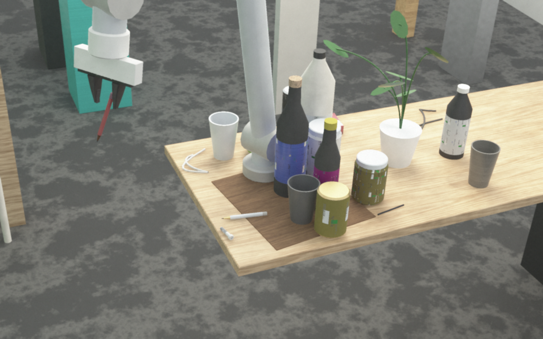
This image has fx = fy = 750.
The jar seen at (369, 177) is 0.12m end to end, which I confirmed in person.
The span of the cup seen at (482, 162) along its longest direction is 0.11m.
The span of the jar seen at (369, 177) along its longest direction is 0.12m.
